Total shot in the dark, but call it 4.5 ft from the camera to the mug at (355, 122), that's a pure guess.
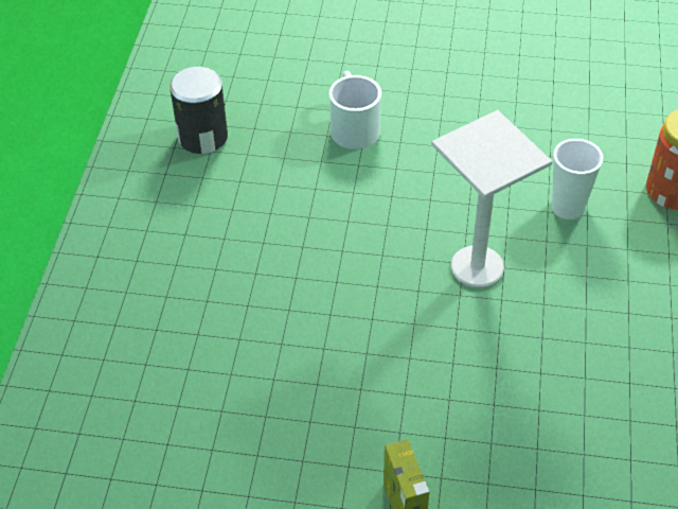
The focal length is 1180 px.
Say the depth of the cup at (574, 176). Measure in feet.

5.1

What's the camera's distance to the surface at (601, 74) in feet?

6

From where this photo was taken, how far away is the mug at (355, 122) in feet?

5.6

